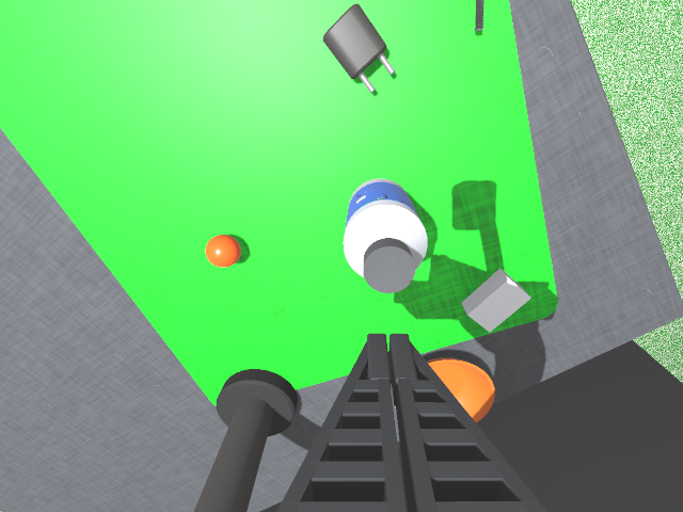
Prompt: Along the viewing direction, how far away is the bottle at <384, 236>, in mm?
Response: It's roughly 198 mm from the lens.

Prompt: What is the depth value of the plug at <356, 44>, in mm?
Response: 234 mm.

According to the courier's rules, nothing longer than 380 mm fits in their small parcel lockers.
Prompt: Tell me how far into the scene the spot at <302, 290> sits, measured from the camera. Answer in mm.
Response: Close to 340 mm.

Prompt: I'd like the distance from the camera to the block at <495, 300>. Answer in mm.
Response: Roughly 306 mm.

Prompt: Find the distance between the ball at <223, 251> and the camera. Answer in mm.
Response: 297 mm or so.

